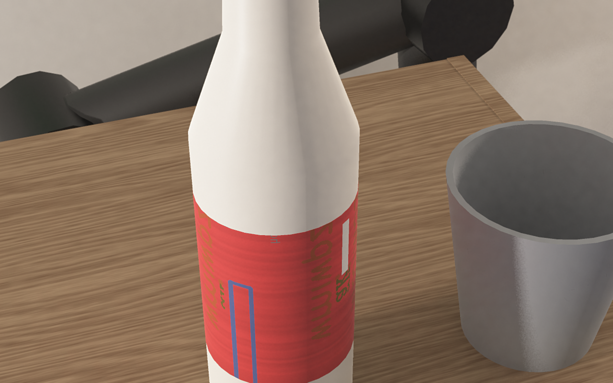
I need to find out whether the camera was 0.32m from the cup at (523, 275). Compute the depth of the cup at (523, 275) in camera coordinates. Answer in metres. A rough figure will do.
0.43m
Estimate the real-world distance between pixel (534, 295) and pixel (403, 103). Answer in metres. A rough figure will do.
0.24m
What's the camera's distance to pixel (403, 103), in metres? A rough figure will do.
0.64m
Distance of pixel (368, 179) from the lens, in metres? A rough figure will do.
0.58m
